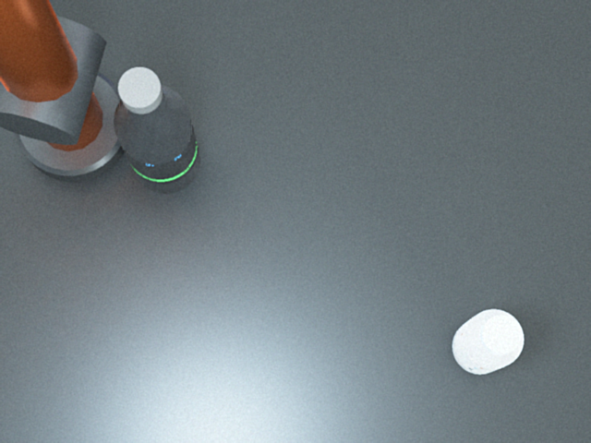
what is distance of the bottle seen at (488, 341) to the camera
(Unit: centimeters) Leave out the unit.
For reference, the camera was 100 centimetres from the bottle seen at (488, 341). 100
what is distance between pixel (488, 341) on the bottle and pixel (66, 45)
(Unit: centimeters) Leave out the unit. 38.8
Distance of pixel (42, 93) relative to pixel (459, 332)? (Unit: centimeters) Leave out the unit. 39.8
